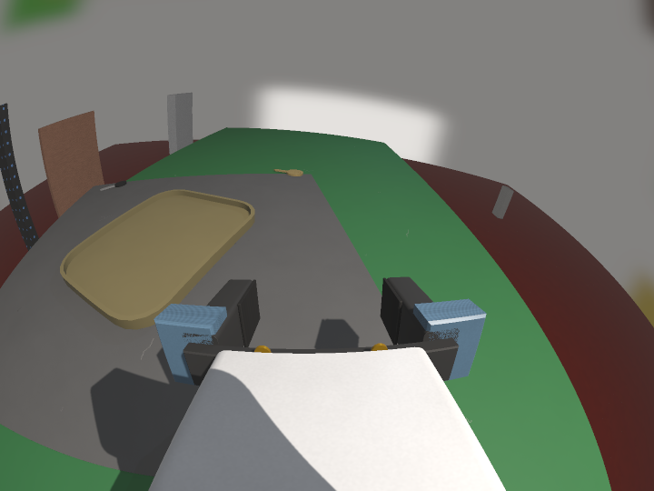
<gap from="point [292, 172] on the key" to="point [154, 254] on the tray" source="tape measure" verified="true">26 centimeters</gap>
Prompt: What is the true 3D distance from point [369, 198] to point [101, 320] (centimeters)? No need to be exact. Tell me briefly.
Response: Straight line: 34 centimeters.

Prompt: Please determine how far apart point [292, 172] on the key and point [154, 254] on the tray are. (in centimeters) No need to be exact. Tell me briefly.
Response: 26 centimeters

